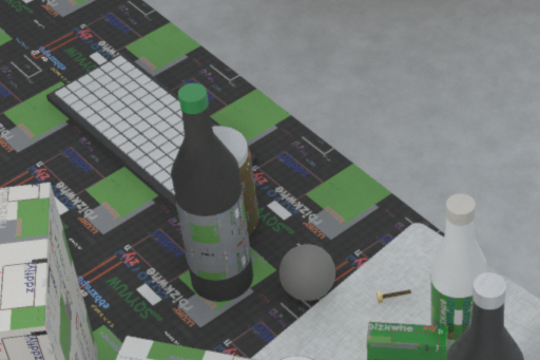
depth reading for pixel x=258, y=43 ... 3.2 m
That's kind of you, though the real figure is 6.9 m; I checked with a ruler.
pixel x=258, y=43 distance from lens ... 6.9 m
